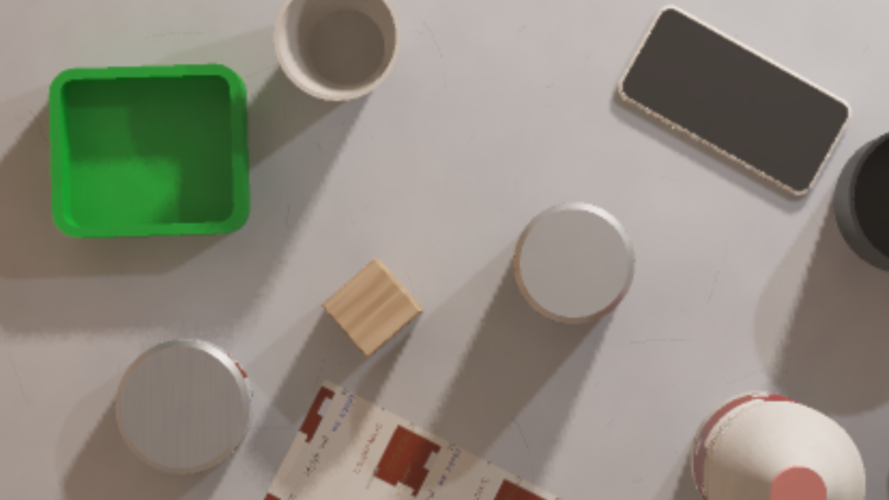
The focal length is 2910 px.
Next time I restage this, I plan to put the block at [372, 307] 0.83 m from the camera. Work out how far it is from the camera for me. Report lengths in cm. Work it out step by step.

Physical size ≈ 4.6 cm
Edges: (344, 331), (399, 283)
Size in the image = √((399 − 344)² + (331 − 283)²) = 73 px
Distance = focal length × physical size ÷ size in the image = 2910 × 4.6 ÷ 73 = 183.4 cm
